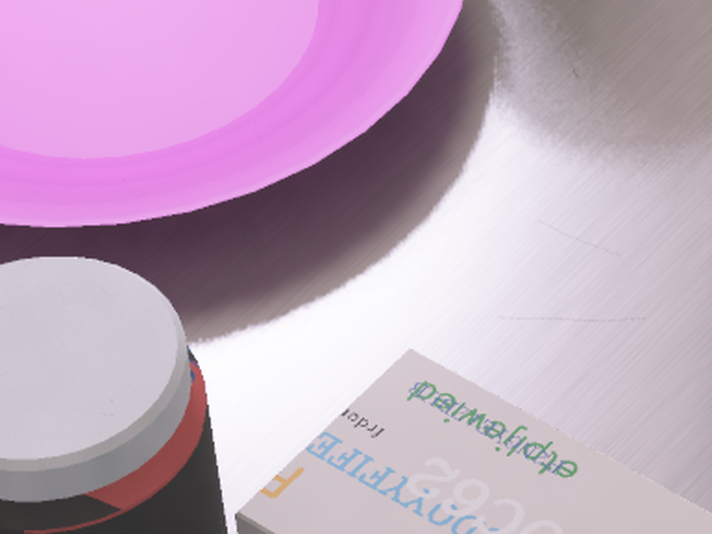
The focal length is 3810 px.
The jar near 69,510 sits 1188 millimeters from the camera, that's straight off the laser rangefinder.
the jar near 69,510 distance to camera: 1188 millimeters.
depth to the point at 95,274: 1227 millimeters.
